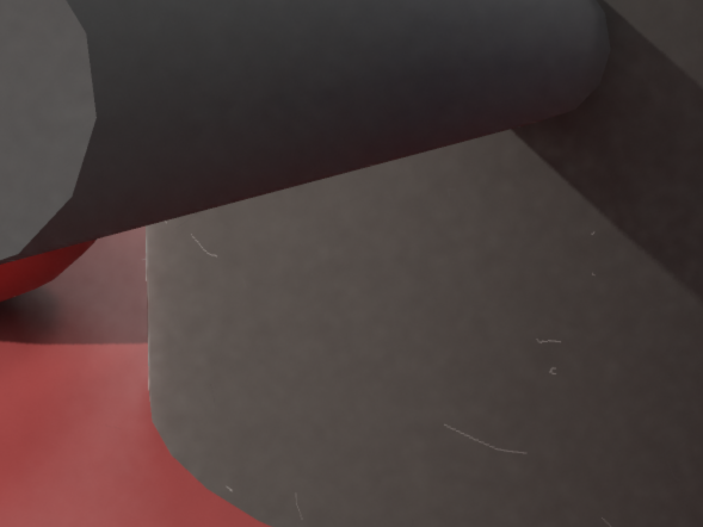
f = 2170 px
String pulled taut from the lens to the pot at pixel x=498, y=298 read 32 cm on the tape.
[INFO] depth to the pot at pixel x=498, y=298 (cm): 32
